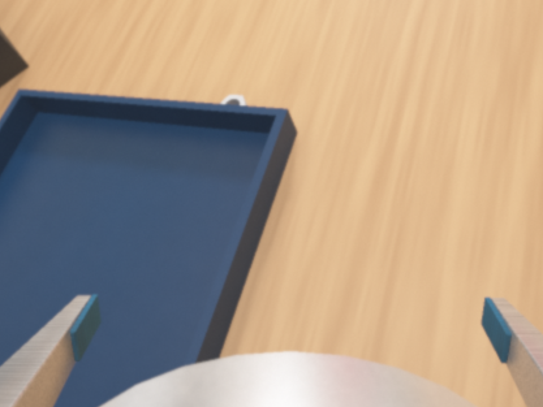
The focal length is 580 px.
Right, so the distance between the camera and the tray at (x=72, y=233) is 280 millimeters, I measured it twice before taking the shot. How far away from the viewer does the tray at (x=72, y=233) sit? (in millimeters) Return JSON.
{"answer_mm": 280}

